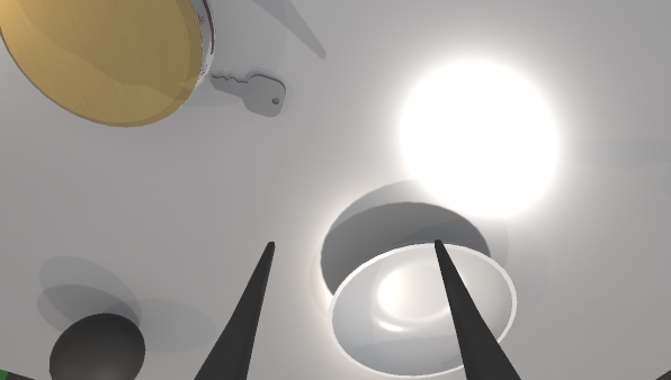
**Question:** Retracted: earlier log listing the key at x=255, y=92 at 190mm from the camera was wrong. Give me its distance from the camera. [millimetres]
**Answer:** The distance between the lens and the key at x=255, y=92 is 231mm.

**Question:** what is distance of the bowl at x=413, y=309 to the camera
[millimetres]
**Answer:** The camera is separated from the bowl at x=413, y=309 by 314mm.

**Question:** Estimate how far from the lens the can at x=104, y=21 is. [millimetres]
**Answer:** Relative to the camera, the can at x=104, y=21 sits at a depth of 183mm.

